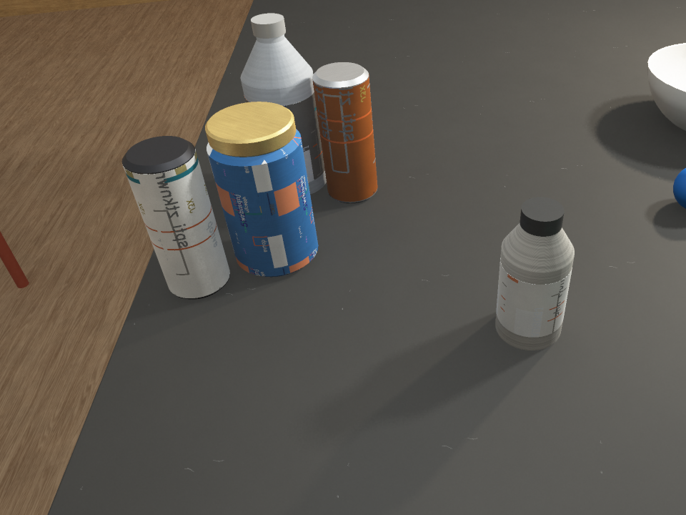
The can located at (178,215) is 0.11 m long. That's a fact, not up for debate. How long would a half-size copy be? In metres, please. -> 0.055 m
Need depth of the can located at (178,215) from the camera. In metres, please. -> 0.384 m
